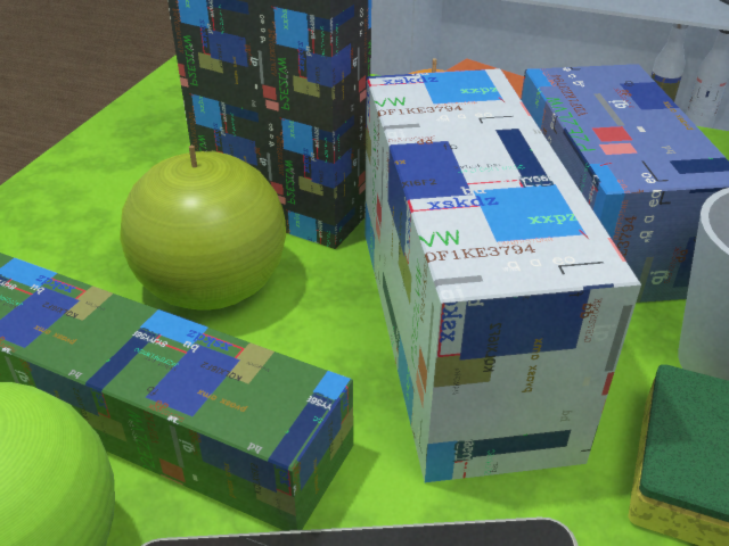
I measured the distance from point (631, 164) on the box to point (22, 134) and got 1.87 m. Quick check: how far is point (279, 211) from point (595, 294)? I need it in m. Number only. 0.14
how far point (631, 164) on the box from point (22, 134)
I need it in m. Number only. 1.87
